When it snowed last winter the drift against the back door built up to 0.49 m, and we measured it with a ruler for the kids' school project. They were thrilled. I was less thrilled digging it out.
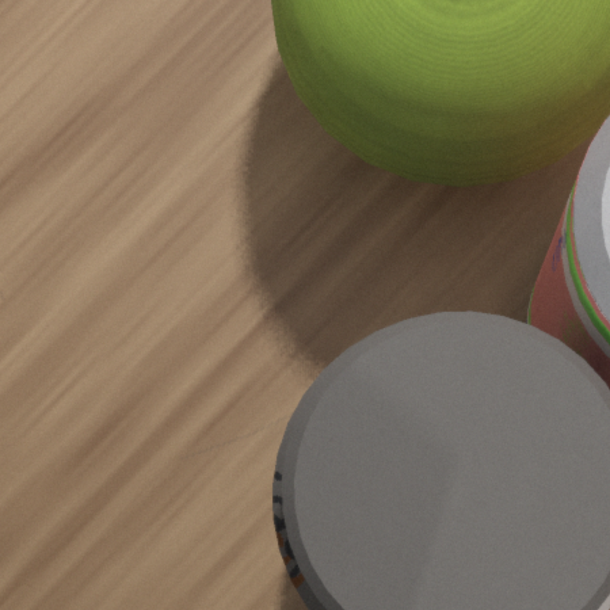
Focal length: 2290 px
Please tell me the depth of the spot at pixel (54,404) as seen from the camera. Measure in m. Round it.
0.49

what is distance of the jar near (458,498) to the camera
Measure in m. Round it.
0.35

